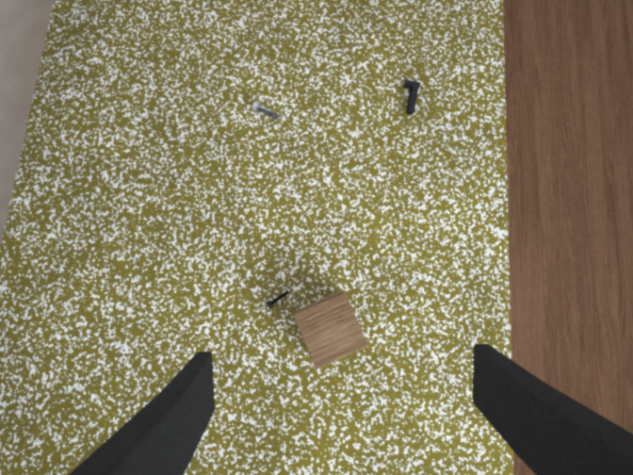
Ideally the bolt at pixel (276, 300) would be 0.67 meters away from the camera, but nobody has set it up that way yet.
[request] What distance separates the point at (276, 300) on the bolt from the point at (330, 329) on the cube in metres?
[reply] 0.069 meters
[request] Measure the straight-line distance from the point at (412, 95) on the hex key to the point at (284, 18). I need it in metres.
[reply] 0.172 meters
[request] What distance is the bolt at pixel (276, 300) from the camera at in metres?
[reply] 0.321 meters
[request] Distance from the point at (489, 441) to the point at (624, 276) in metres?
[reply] 1.407 meters
